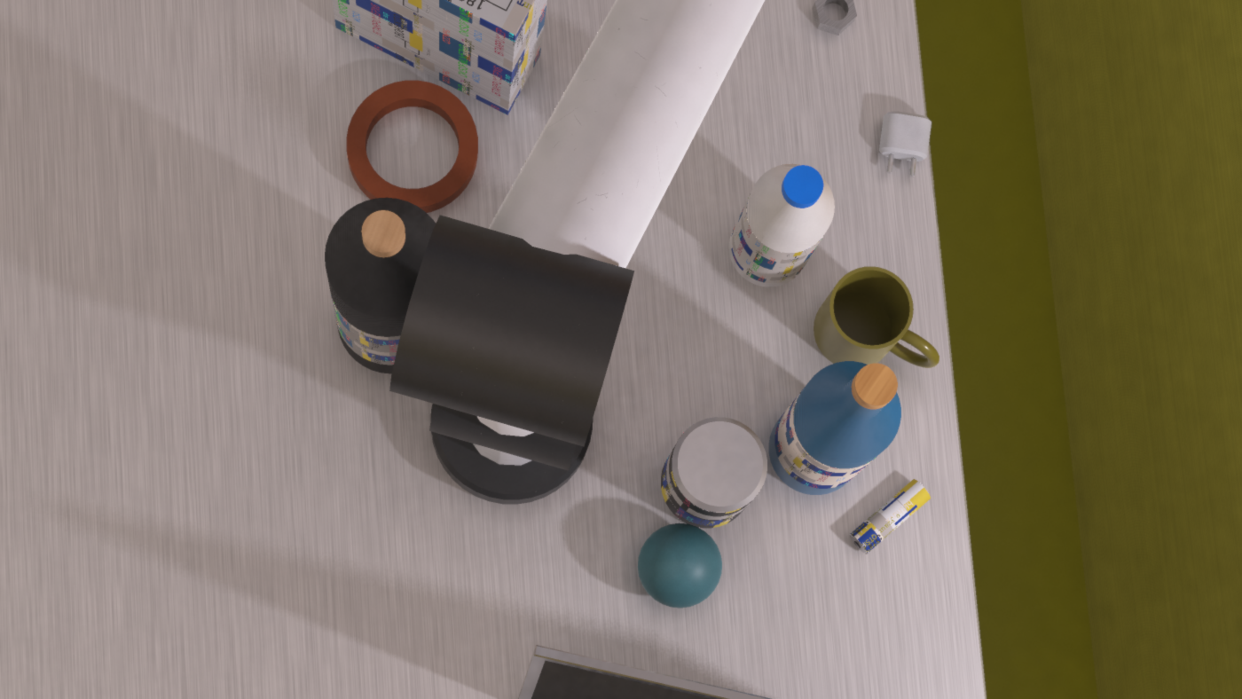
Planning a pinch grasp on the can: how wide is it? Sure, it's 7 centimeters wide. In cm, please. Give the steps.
Actual span ≈ 7.0 cm (from the question)
No estimate is needed, so the answer is 7.0 cm.
